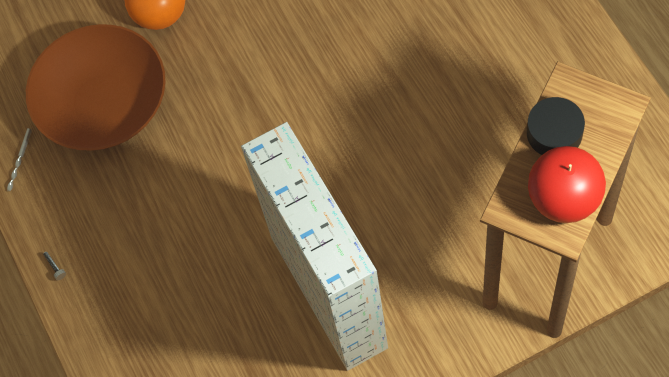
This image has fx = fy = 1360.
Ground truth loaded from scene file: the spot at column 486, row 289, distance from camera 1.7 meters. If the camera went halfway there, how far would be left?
0.85 meters.

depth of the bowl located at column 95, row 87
1.94 meters.

